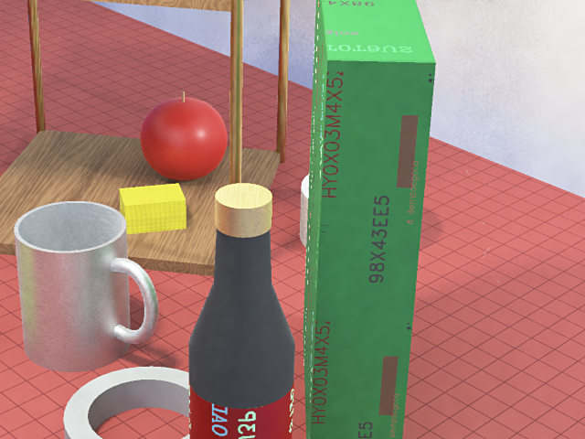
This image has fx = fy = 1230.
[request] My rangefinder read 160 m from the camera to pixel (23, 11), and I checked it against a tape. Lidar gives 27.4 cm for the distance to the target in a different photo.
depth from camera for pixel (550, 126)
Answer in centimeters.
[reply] 127.7 cm.
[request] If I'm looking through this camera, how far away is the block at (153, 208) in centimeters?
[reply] 106 cm.
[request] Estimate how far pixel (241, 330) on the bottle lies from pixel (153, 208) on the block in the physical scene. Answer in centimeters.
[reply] 41.6 cm.
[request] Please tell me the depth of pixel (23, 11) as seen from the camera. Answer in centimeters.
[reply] 160 m can't be right. It looks like about 162.5 cm.
